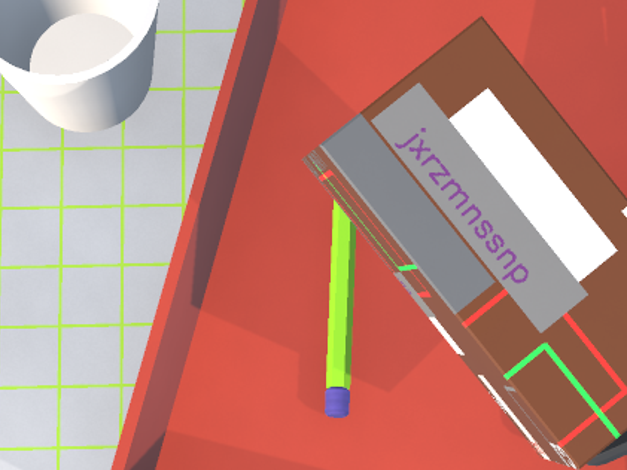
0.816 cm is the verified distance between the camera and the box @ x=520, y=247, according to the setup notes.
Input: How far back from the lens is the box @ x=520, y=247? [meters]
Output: It looks closer to 0.816 meters, so I'd double-check that 0.816 cm.
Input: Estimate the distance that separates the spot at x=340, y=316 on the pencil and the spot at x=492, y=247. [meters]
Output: 0.126 meters.
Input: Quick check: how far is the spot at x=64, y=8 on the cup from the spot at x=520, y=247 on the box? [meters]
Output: 0.227 meters.
